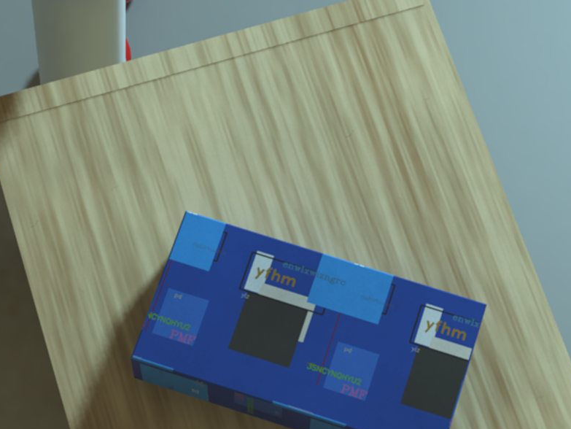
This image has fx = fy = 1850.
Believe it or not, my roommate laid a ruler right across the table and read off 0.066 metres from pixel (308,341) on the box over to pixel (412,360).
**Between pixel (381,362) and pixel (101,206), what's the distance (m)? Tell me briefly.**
It comes to 0.225 metres.

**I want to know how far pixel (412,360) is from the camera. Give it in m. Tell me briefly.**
It's 1.161 metres away.

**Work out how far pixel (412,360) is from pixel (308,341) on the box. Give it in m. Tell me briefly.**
Straight line: 0.066 metres.

